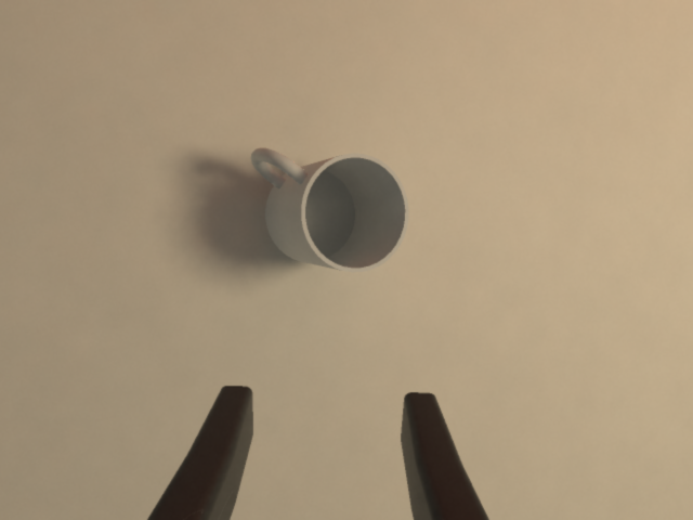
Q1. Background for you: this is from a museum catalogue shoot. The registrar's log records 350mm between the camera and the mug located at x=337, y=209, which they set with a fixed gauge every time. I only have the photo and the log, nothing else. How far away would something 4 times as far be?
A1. 1400mm.

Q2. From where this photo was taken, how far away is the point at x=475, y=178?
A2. 396mm.

